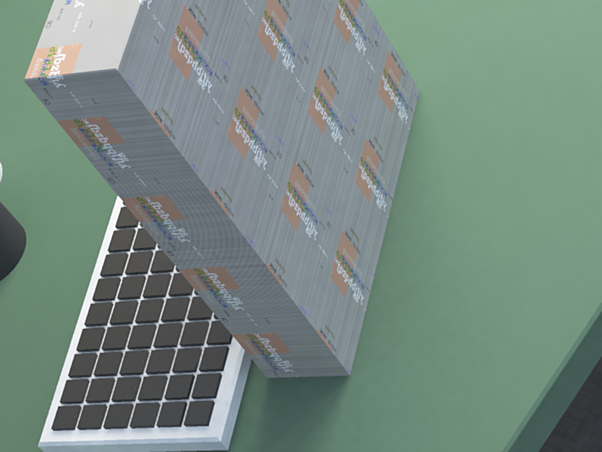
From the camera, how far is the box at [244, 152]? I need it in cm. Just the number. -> 110
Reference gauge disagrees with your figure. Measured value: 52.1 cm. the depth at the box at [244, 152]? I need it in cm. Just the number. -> 52.1
